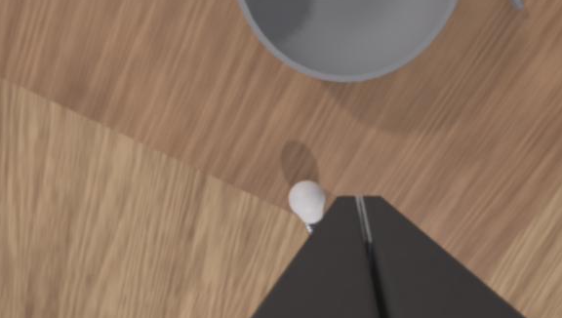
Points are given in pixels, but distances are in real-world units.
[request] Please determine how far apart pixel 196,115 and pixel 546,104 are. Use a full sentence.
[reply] As the crow flies, pixel 196,115 to pixel 546,104 is 0.201 meters.
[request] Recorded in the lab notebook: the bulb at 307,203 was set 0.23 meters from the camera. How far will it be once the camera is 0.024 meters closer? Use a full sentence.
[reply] That would be 0.206 meters.
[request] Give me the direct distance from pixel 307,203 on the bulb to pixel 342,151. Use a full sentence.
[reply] A straight line from pixel 307,203 on the bulb to pixel 342,151 would be 0.039 meters long.
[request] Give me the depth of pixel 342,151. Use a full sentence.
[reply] The distance between the lens and pixel 342,151 is 0.24 meters.
